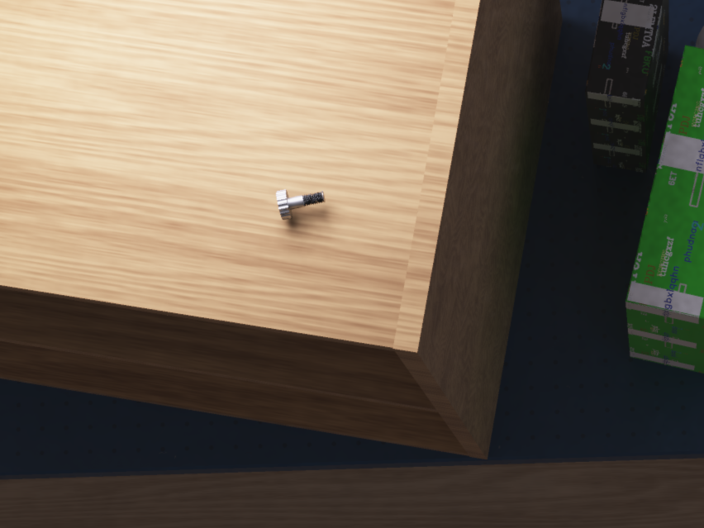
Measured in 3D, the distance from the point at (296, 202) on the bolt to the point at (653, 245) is 31.1 centimetres.
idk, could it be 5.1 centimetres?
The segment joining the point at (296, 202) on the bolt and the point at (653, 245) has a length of 31.1 centimetres.
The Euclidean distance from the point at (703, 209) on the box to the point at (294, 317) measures 33.7 centimetres.
